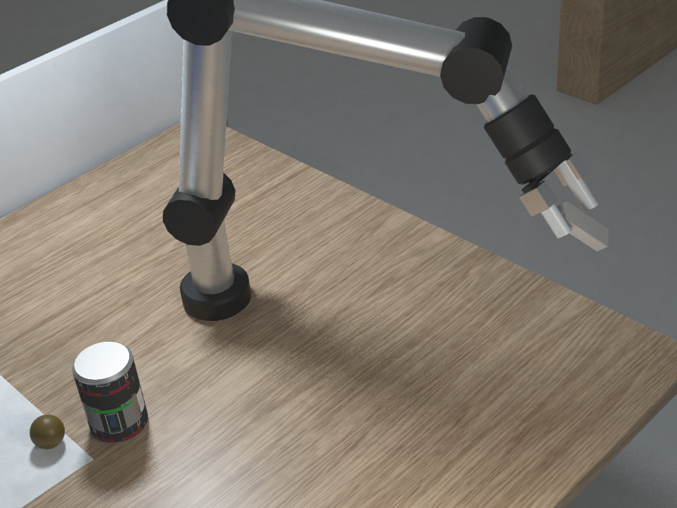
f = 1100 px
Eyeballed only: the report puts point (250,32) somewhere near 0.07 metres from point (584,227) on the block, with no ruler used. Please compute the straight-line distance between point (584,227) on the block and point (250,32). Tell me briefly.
Close to 0.46 metres.
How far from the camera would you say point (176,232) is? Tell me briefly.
I'd say 1.46 metres.
